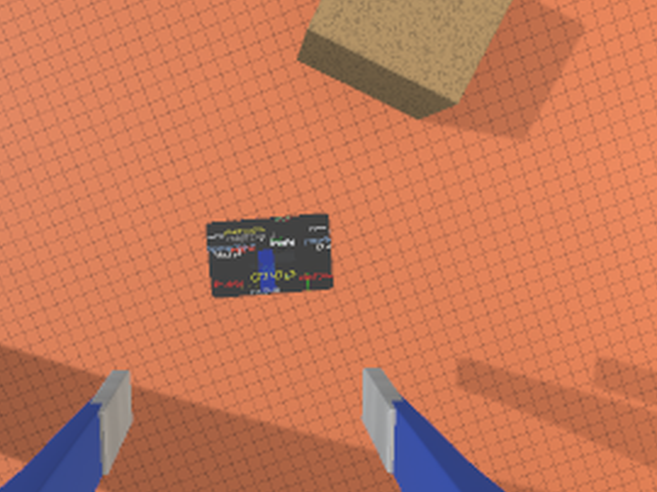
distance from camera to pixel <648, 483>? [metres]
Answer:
Around 0.388m.
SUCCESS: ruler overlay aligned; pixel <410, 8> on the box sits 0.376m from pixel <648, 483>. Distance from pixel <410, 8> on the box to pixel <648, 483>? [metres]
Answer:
The stated value is 0.376m.
